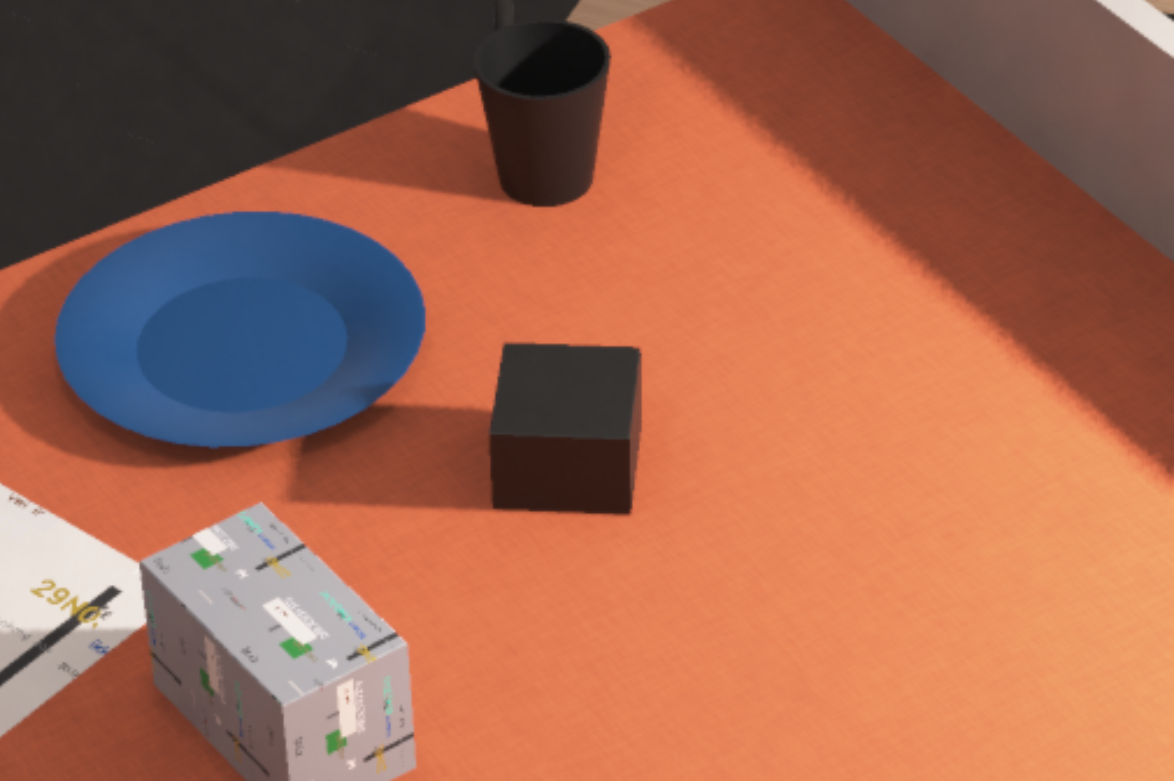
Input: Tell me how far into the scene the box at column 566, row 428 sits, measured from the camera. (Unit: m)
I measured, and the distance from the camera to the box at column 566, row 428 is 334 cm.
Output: 3.34 m
